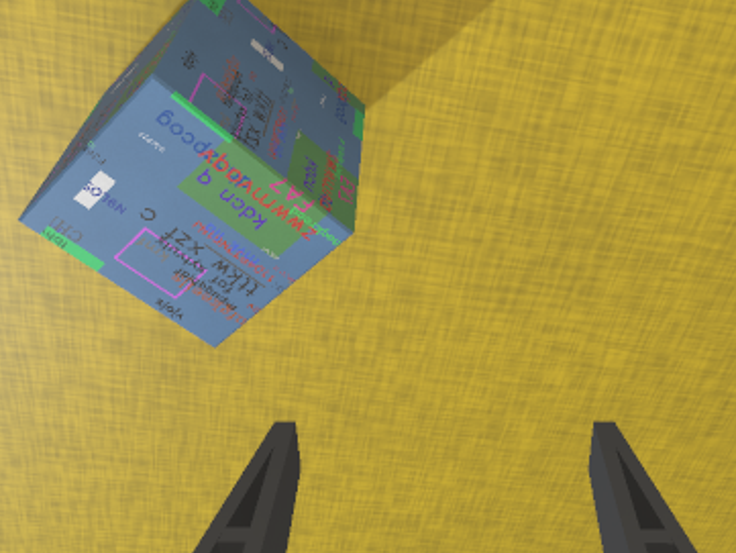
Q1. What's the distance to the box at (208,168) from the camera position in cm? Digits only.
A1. 21.8

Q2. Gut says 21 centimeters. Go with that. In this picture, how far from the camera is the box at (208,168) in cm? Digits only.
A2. 21.8

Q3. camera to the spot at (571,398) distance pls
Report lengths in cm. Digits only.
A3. 38.4

